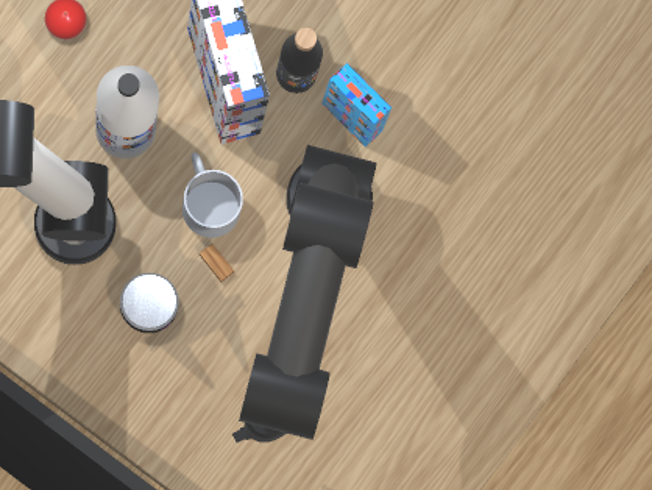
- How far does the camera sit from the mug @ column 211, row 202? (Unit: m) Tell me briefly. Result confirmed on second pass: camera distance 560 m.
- About 5.48 m, going by the photo. Is 560 m a typo?
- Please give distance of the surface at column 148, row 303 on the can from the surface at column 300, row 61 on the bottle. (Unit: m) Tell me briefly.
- Somewhere around 0.41 m.
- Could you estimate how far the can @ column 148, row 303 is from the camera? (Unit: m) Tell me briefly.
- Roughly 5.41 m.
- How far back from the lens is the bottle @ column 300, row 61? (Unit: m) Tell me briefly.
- Roughly 5.36 m from the viewpoint.
